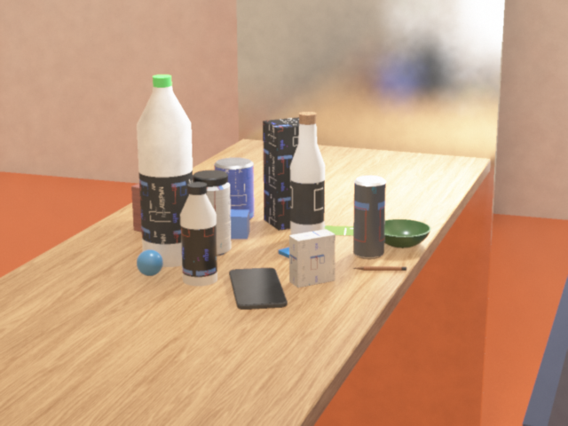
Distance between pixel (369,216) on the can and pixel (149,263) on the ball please Roughly 37 centimeters
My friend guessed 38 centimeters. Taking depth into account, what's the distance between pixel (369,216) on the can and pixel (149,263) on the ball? Roughly 37 centimeters
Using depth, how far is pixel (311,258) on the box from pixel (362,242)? Roughly 15 centimeters
